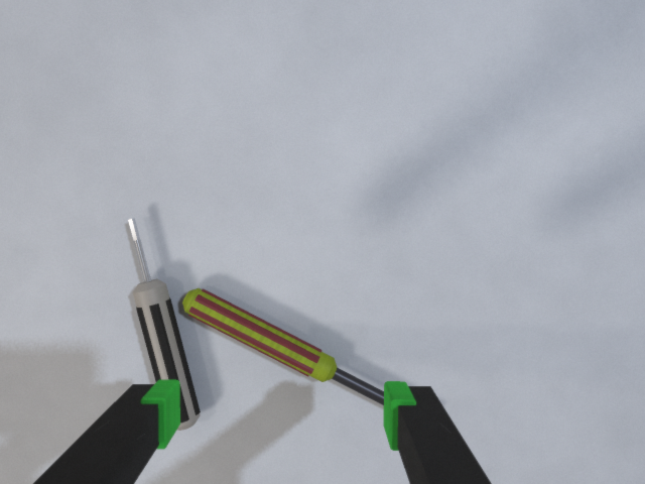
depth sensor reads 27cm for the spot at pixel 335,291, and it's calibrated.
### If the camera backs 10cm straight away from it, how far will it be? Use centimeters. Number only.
37

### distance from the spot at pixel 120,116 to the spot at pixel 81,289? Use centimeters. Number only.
9.7

